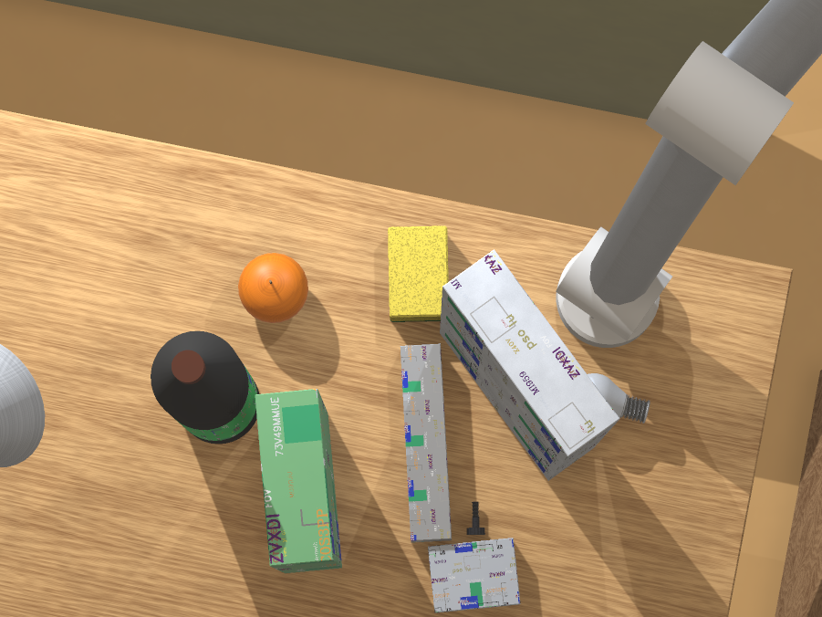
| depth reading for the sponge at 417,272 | 227 cm. |
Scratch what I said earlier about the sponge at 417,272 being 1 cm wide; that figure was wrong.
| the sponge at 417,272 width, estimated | 6 cm. |
